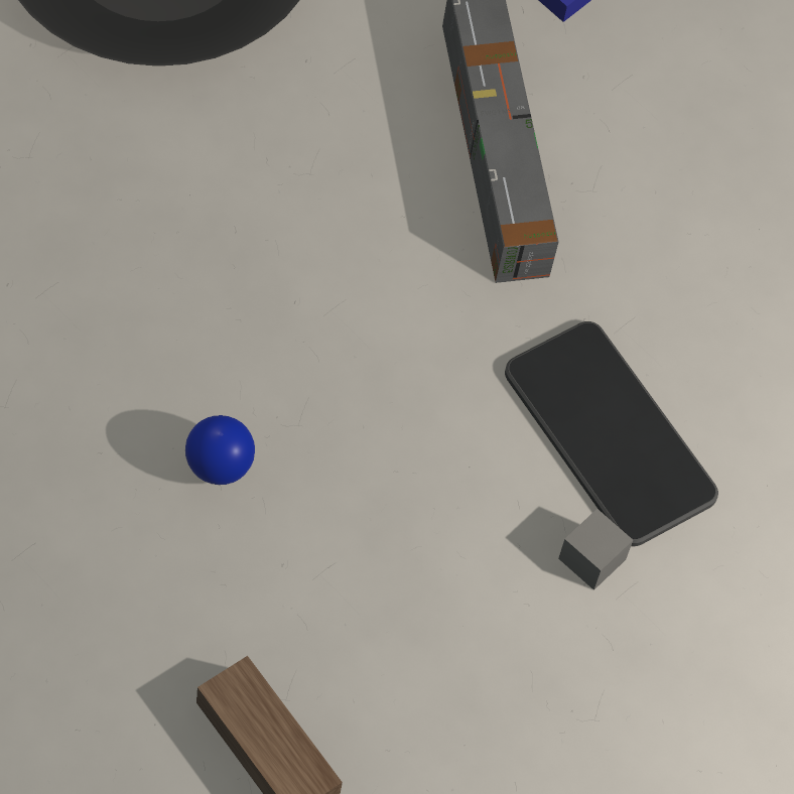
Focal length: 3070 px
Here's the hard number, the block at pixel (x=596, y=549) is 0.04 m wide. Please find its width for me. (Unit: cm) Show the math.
Actual size = 4.0 cm (given)
So the width is 4.0 cm.
